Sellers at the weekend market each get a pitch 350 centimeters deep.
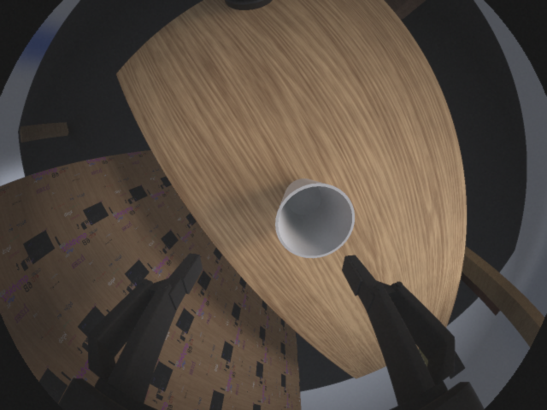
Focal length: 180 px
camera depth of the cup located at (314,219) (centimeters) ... 26.5
